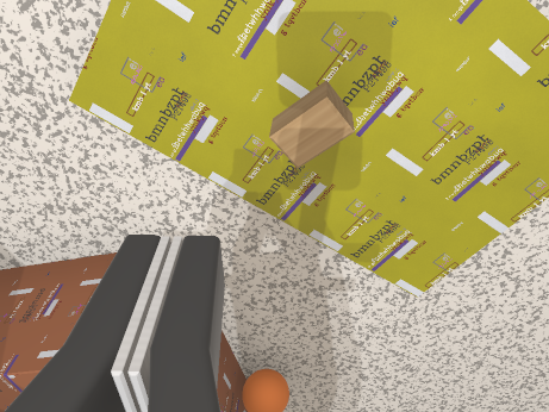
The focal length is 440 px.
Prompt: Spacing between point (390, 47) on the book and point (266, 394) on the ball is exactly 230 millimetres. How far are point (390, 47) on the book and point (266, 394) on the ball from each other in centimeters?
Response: 23

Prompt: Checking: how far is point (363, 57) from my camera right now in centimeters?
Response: 16.7

